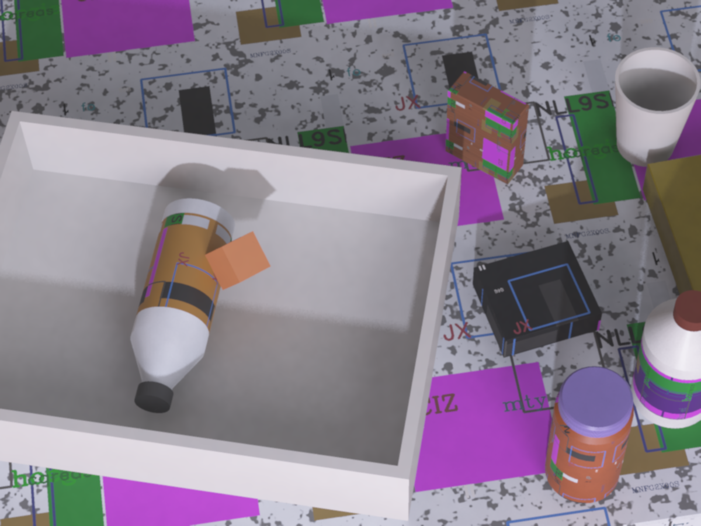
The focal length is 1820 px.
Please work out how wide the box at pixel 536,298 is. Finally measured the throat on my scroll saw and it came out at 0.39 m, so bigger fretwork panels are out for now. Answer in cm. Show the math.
Distance from the camera: about 155.0 cm
Edge pixels: (484, 313), (588, 283)
Span in the image = sqrt((588 - 484)^2 + (313 - 283)^2) = 108 px
Actual span = distance from the camera * span in the image / focal length = 155.0 * 108 / 1820 = 9.2 cm
